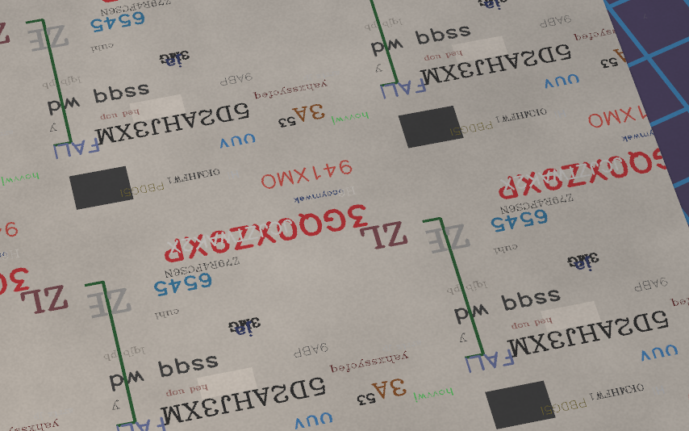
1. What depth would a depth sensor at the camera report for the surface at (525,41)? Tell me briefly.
It's roughly 33 inches from the lens.
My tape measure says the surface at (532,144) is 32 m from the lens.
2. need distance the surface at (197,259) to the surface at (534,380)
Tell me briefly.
roughly 4 inches
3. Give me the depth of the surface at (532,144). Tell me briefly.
32 m can't be right. It looks like about 32 inches.
